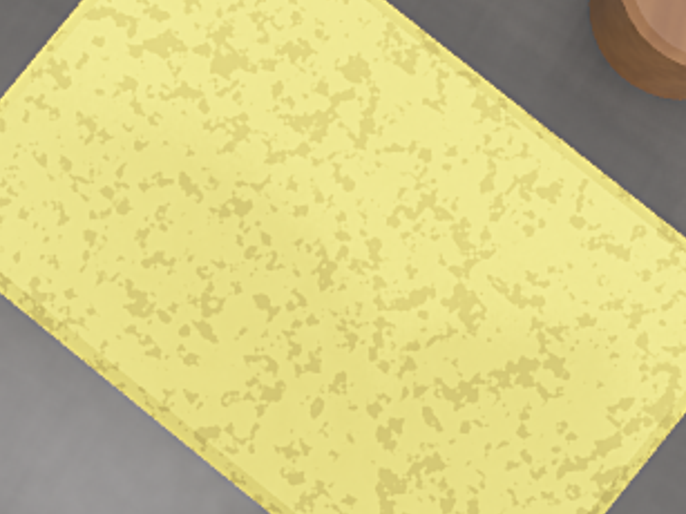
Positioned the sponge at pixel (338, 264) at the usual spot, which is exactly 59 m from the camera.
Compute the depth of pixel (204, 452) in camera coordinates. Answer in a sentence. It's roughly 0.202 m from the lens.
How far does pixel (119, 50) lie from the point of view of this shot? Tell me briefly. Depth: 0.206 m.
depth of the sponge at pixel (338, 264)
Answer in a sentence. It looks closer to 0.204 m, so I'd double-check that 59 m.
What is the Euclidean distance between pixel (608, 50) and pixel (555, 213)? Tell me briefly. Looks like 0.044 m.
